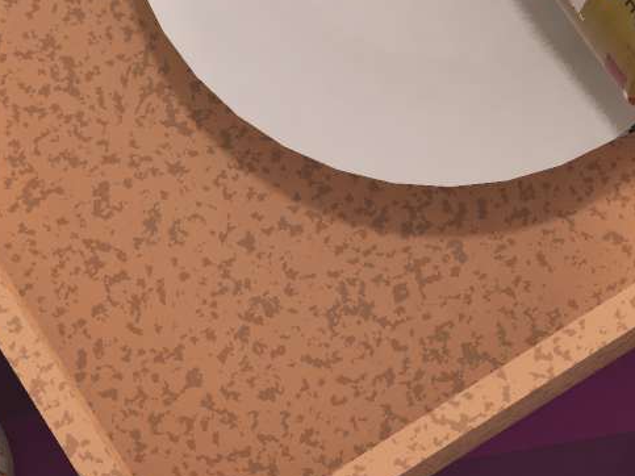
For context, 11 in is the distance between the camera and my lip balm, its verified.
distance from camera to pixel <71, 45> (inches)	42
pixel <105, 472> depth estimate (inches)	38
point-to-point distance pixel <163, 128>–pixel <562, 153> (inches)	5
